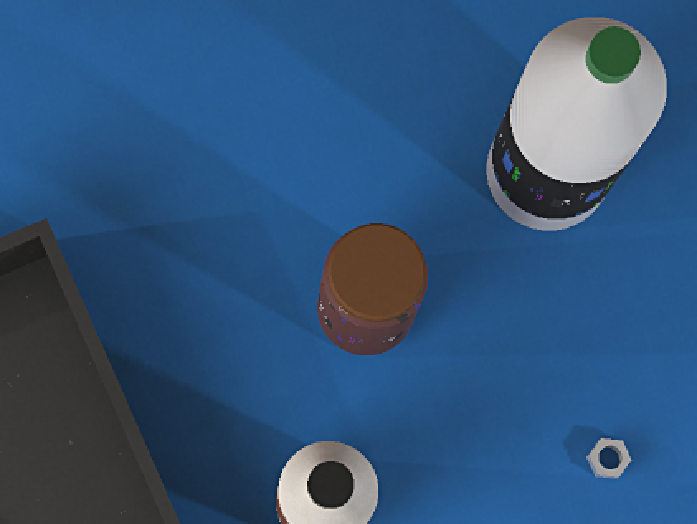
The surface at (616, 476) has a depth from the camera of 5 ft.
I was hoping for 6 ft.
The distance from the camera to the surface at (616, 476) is 5 ft.
